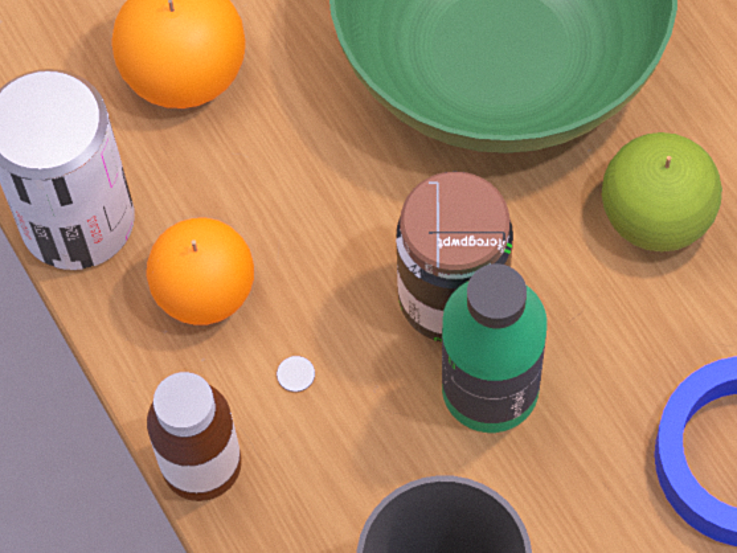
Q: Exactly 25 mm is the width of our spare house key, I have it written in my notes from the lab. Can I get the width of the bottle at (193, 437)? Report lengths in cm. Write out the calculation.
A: Distance from the camera ≈ 110.4 cm
Endpoints: (153, 446), (234, 426)
Size in the image = √((234 - 153)² + (446 - 426)²) = 83 px
Focal length ≈ 2140 px
True size = distance from the camera × size in the image / focal length = 110.4 × 83 / 2140 = 4.3 cm
